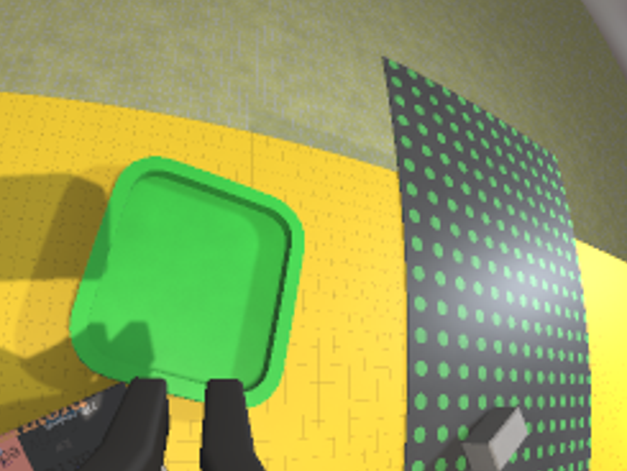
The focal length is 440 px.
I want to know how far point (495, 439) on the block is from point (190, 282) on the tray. My estimate is 21 centimetres.
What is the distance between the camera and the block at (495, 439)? That's 24 centimetres.
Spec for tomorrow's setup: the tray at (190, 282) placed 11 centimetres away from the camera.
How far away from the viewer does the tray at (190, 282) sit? Its depth is about 20 centimetres.
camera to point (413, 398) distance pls It's about 25 centimetres away.
